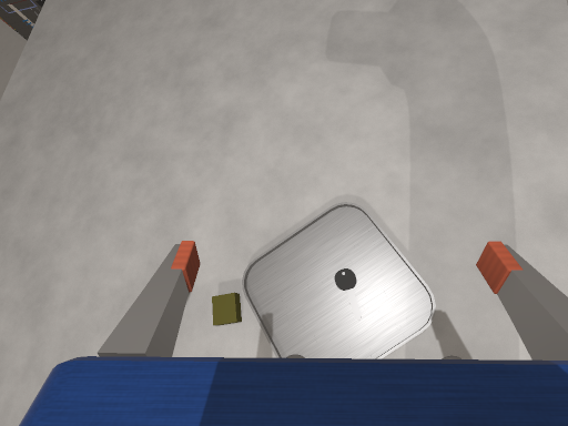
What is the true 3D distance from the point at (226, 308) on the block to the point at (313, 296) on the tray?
10 centimetres

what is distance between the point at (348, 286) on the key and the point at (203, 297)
17.8 centimetres

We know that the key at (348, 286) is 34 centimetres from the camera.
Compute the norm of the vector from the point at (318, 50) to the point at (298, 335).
39.4 centimetres

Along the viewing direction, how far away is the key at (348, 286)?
34 centimetres

